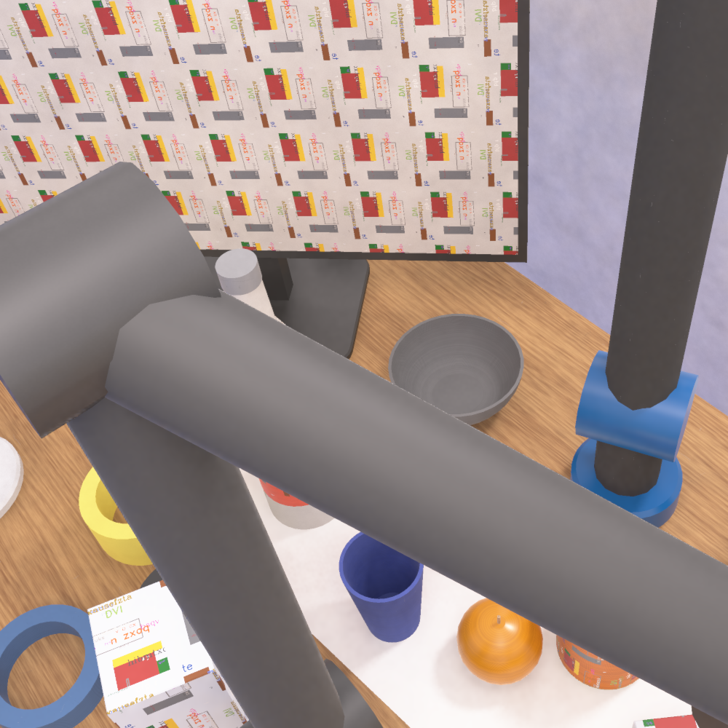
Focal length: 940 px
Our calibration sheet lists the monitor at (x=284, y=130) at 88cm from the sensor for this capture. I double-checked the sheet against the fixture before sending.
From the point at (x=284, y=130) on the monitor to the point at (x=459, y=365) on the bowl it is 30cm.
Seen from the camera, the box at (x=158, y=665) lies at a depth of 61cm.
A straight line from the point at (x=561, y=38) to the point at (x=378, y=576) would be 79.1cm long.
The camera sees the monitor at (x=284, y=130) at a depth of 88cm.
